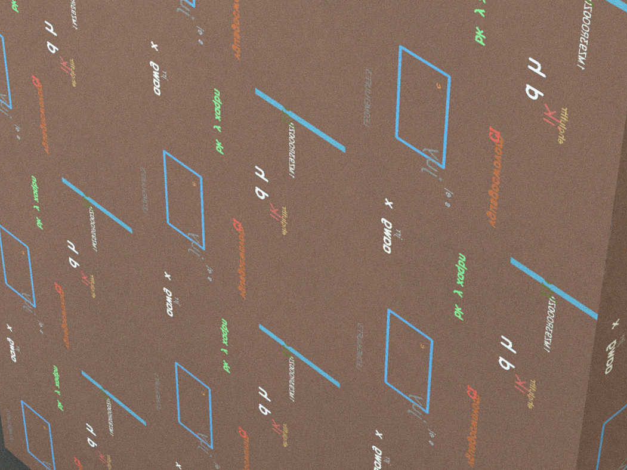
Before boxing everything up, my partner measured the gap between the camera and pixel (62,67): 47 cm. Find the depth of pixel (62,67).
47 cm.
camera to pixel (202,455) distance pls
Approximately 52 cm.
